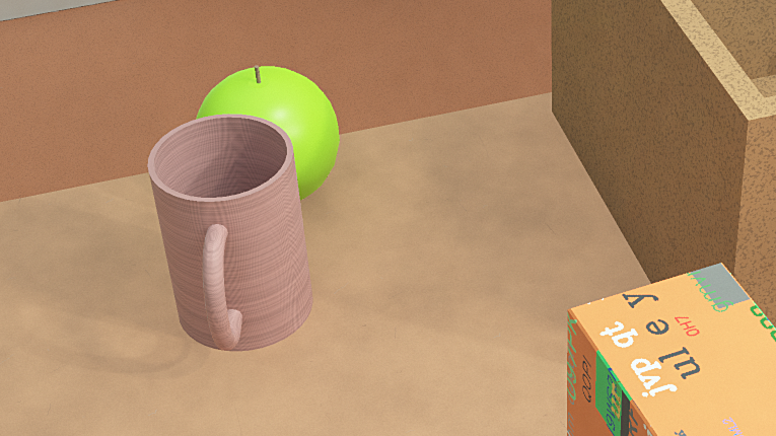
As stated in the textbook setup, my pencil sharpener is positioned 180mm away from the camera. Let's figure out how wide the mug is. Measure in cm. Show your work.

Distance from the camera ~ 82.3 cm
Endpoints: (164, 246), (301, 218)
Size in the image = sqrt((301 - 164)**2 + (246 - 218)**2) = 140 px
Focal length ~ 1660 px
True size = distance from the camera * size in the image / focal length = 82.3 * 140 / 1660 = 6.9 cm
